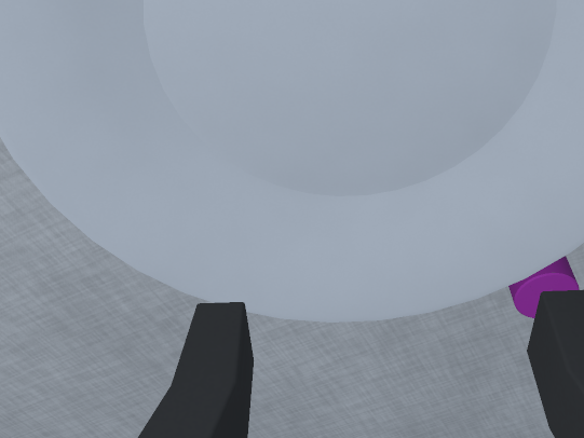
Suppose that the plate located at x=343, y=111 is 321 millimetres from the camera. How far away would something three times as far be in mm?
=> 963 millimetres
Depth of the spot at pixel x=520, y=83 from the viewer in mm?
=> 310 millimetres
